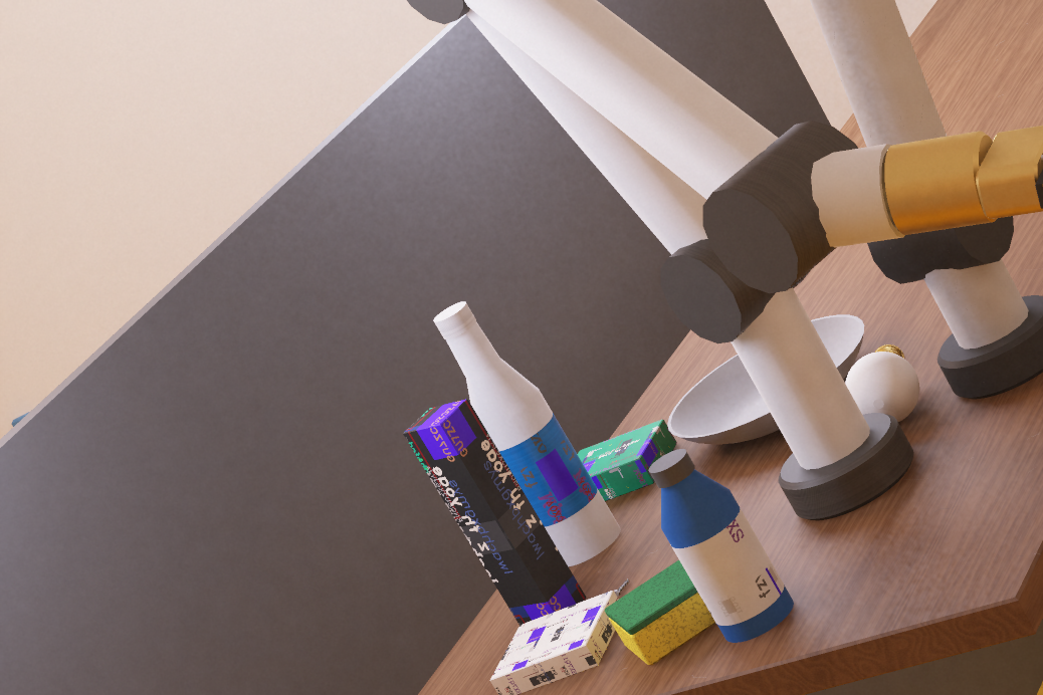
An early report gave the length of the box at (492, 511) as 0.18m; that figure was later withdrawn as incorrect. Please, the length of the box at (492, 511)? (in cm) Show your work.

Depth: about 223.6 cm
Endpoints: (430, 408), (553, 612)
Span in the image = sqrt((553 - 430)^2 + (612 - 408)^2) = 238 px
Focal length: about 2870 px
Real span = depth * span in the image / focal length = 223.6 * 238 / 2870 = 18.5 cm
